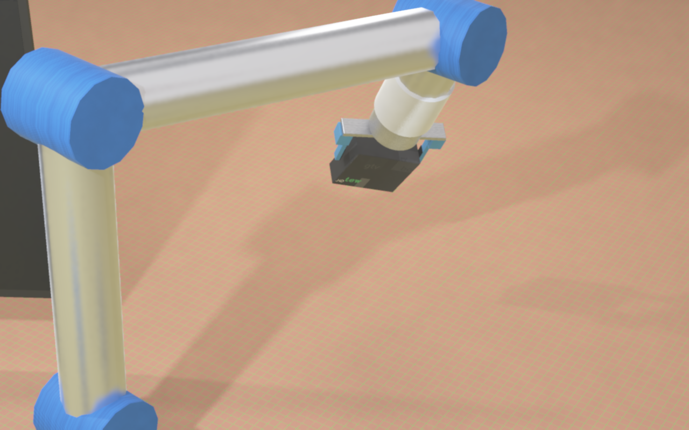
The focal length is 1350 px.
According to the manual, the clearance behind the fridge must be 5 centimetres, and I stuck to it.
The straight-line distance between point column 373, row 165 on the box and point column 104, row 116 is 50 centimetres.
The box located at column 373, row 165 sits 162 centimetres from the camera.
